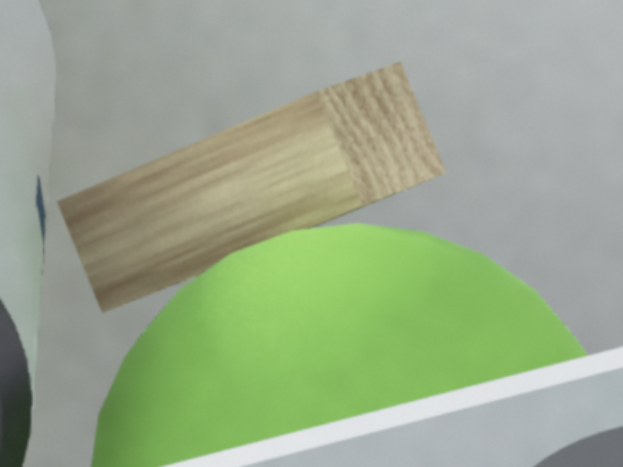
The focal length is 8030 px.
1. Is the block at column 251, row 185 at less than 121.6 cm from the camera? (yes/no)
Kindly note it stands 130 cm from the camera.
No.
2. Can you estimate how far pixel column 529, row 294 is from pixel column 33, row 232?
8 cm.
